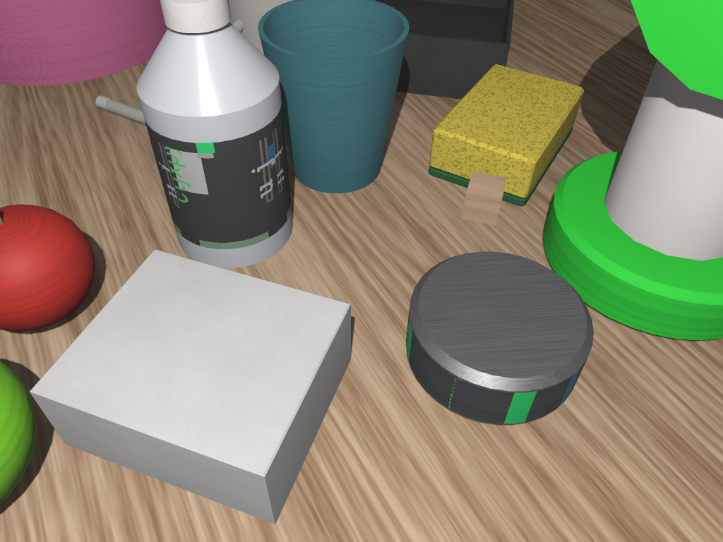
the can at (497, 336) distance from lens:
267 millimeters.
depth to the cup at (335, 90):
330 millimeters.
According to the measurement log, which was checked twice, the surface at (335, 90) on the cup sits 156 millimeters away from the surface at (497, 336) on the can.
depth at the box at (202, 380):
231 millimeters.
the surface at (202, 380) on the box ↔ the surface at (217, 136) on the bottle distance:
112 millimeters.
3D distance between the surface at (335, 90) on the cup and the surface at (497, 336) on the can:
156 millimeters.
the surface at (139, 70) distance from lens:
491 millimeters.
